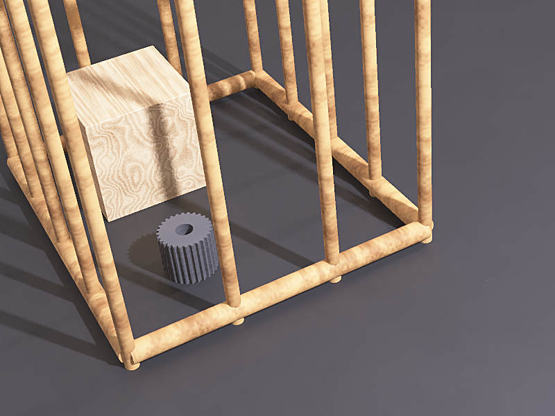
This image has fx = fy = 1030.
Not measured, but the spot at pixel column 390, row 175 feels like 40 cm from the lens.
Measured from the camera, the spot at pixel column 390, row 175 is 55 cm away.
